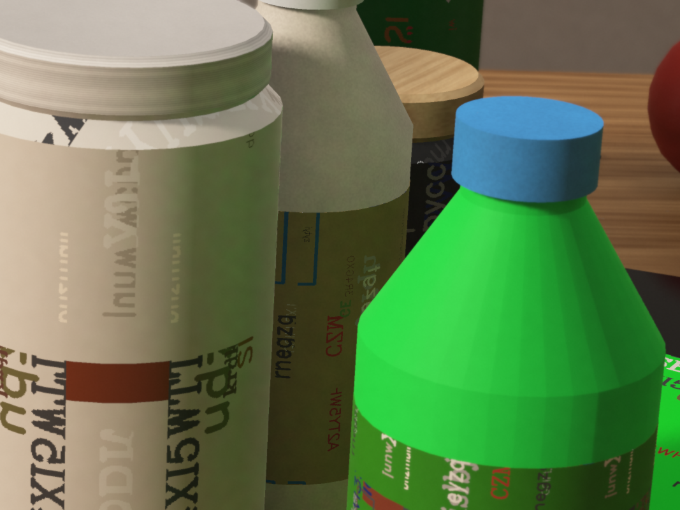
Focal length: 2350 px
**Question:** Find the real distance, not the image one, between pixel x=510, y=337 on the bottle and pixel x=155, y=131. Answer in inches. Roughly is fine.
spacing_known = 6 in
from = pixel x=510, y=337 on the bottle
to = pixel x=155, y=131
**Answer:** 6 in.

